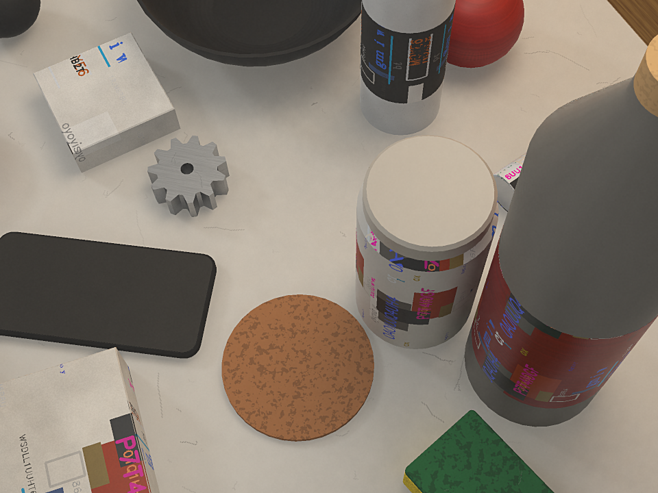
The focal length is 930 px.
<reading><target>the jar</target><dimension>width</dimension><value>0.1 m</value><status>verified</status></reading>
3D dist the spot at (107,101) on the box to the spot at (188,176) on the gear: 0.114 m.
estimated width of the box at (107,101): 0.104 m.
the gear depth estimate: 0.86 m.
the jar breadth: 0.1 m.
